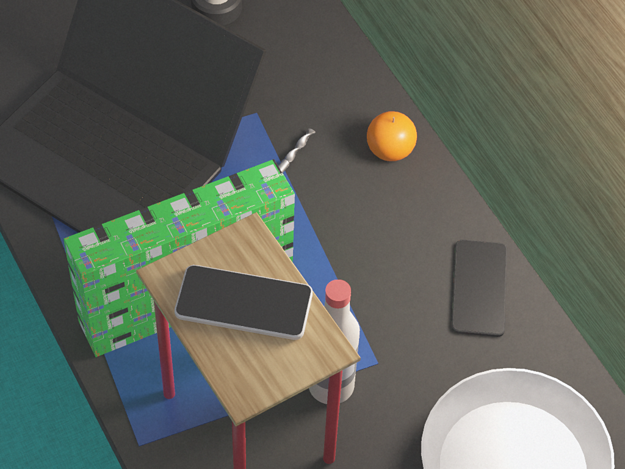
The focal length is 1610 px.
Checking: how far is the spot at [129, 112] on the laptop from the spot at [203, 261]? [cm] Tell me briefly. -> Estimated: 52 cm.
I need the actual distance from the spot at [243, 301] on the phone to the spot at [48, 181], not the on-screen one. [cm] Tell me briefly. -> Around 54 cm.
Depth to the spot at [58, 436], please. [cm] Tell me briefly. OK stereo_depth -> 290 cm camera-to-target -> The camera is 290 cm from the spot at [58, 436].
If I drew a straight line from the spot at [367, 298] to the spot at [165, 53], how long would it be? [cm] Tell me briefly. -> It comes to 45 cm.
